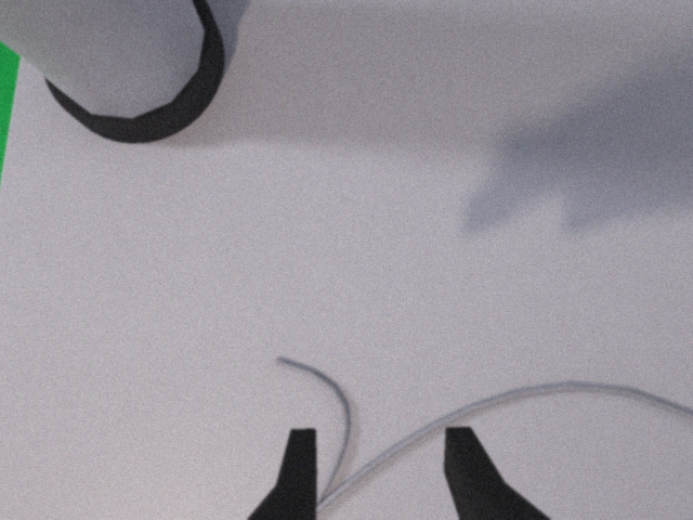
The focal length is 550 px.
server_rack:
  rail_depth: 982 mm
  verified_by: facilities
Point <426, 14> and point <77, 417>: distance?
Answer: 266 mm.
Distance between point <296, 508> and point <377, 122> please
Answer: 209 mm.
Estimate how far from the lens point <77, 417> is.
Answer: 255 mm.
